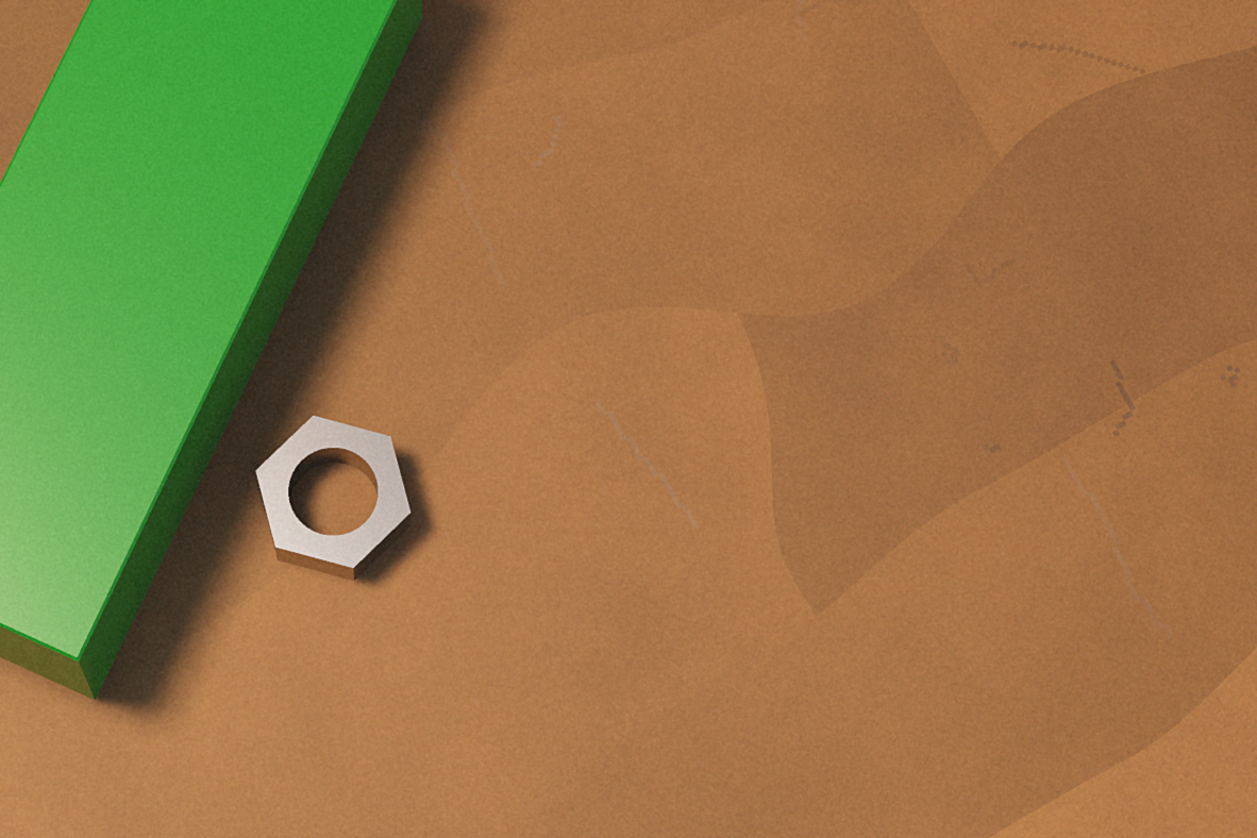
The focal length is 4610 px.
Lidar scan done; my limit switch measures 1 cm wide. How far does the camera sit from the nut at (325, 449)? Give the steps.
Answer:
Actual span ≈ 1.9 cm
Opposite edges: (266, 516), (401, 480)
Span in the image = √((401 - 266)² + (516 - 480)²) = 140 px
Depth = focal length × actual span / span in the image = 4610 × 1.9 / 140 = 62.6 cm
